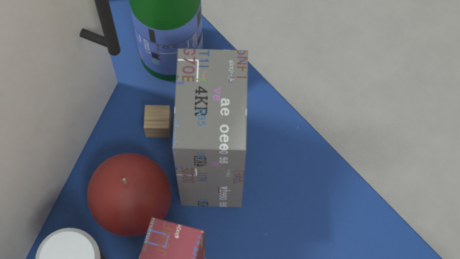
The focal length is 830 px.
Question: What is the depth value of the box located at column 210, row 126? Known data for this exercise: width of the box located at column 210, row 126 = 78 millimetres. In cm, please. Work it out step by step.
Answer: True size ≈ 7.8 cm, as given
Edge pixels: (173, 126), (246, 128)
Apparent size = √((246 - 173)² + (128 - 126)²) = 73 px
Distance = focal length × true size / apparent size = 830 × 7.8 / 73 = 88.7 cm
